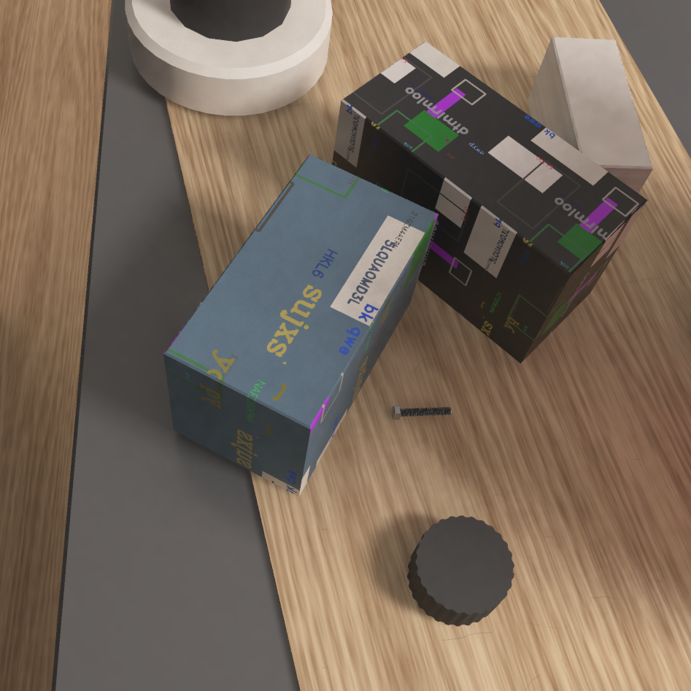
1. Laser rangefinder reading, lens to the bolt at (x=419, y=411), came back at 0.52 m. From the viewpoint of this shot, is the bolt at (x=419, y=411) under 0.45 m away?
No
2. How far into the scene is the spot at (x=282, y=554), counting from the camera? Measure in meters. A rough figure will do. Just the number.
0.48
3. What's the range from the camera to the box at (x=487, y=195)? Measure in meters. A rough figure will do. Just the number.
0.49
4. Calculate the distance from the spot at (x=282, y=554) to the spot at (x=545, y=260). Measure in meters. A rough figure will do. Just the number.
0.21
